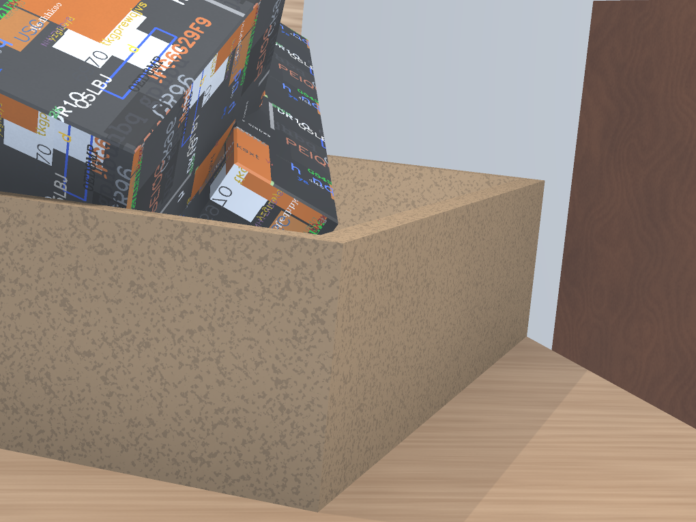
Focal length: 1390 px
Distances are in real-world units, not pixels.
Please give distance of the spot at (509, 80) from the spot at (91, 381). ~4.139 metres
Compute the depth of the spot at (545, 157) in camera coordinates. ~4.378 metres
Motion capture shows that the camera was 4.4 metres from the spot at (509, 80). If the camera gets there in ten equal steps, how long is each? 0.44 metres
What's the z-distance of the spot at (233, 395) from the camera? ~0.38 metres
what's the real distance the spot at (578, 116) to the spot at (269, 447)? ~3.967 metres
